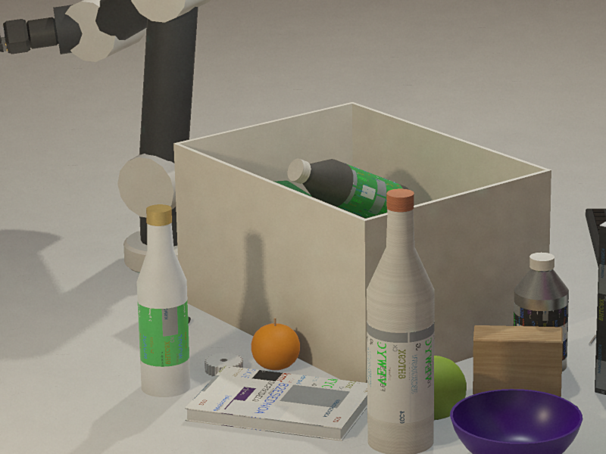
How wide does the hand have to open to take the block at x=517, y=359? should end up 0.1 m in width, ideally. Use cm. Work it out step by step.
Distance from the camera ~ 262.4 cm
Endpoints: (473, 359), (561, 362)
Span in the image = sqrt((561 - 473)**2 + (362 - 359)**2) = 88 px
Focal length ~ 2200 px
Real span = distance from the camera * span in the image / focal length = 262.4 * 88 / 2200 = 10.5 cm
